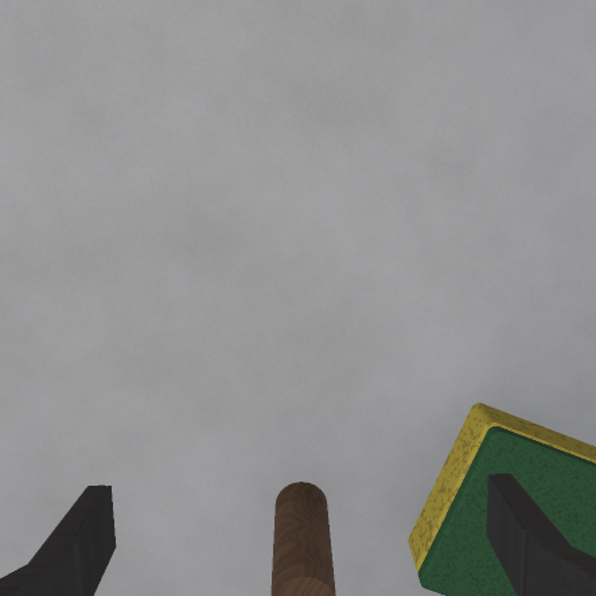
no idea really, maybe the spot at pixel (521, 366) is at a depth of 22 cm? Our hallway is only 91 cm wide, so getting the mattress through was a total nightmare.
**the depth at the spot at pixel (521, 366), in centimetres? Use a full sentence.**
The z-distance from the camera to the spot at pixel (521, 366) is 22.6 cm.

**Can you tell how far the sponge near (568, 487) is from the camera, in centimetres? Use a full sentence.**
Measured from the camera, the sponge near (568, 487) is 20.9 cm away.

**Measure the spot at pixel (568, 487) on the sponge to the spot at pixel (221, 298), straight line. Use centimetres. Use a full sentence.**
The Euclidean distance from the spot at pixel (568, 487) on the sponge to the spot at pixel (221, 298) measures 13 cm.

